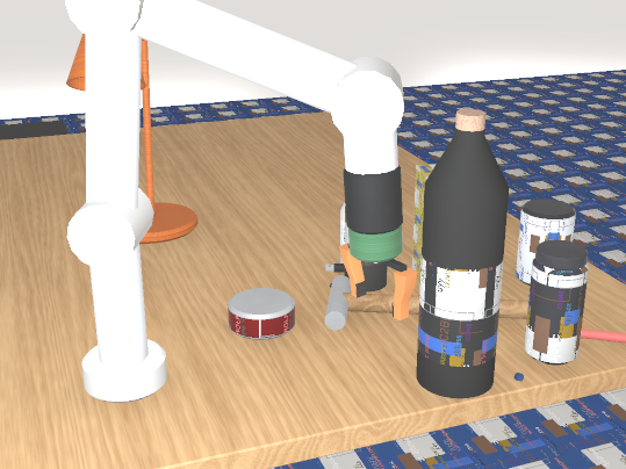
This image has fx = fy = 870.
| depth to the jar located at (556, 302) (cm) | 99.1 |
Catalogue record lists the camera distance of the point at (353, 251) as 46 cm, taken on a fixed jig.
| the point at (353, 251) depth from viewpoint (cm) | 46 |
